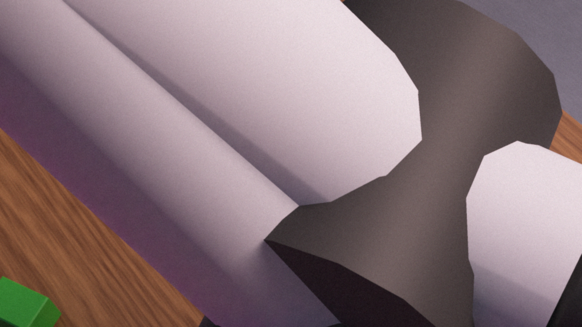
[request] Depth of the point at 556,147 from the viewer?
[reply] 23.9 inches
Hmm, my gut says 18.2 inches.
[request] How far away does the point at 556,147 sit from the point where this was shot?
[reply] 23.9 inches
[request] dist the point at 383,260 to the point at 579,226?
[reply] 2.5 inches
